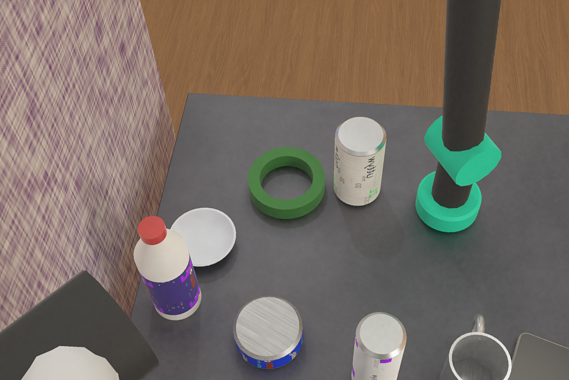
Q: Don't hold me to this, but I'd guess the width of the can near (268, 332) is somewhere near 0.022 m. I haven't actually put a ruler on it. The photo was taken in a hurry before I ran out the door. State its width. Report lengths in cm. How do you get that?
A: Depth ≈ 85.0 cm
Endpoints: (234, 340), (302, 323)
Size in the image = √((302 - 234)² + (340 - 323)²) = 70 px
Focal length ≈ 700 px
Actual size = depth · size in the image / focal length = 85.0 · 70 / 700 = 8.5 cm
